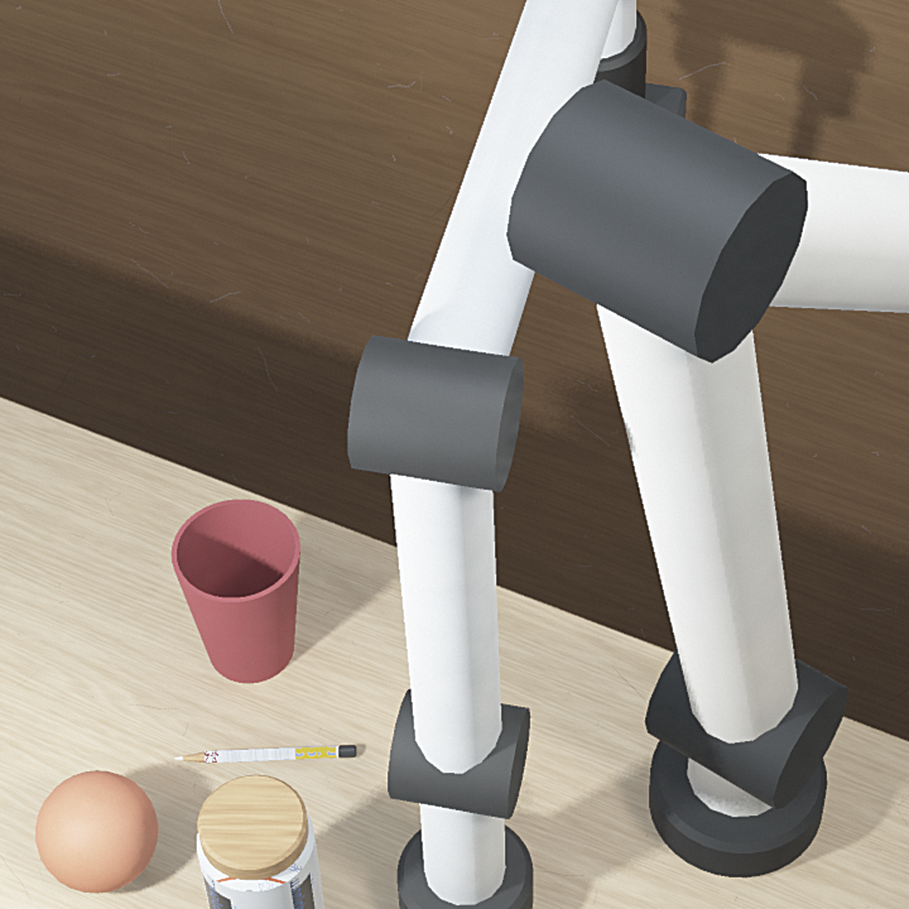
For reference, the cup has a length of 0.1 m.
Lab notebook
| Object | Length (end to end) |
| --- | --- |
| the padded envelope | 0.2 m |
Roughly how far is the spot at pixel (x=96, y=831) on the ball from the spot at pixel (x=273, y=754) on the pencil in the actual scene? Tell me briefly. 0.12 m
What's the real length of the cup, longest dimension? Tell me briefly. 0.1 m end to end.
